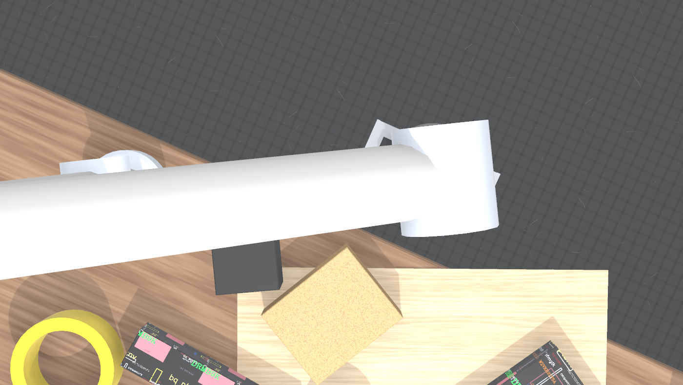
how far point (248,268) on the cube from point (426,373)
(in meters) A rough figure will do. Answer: 0.22m
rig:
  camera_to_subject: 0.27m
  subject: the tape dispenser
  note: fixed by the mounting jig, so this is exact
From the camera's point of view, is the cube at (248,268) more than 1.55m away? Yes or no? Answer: no
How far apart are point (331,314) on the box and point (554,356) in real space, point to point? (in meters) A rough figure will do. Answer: 0.23m
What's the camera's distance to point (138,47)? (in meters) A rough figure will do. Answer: 1.89m
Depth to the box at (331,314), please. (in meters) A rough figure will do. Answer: 1m
